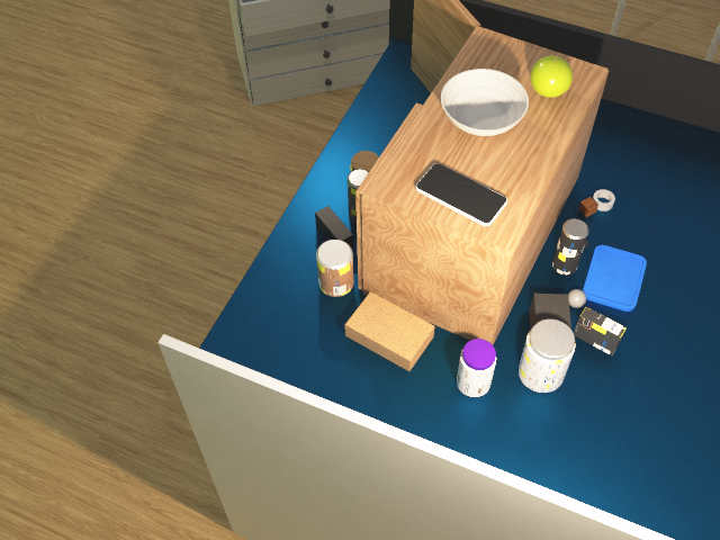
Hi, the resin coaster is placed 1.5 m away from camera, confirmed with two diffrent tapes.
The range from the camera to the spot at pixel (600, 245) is 1.92 m.
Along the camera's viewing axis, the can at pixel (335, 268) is 1.77 m out.
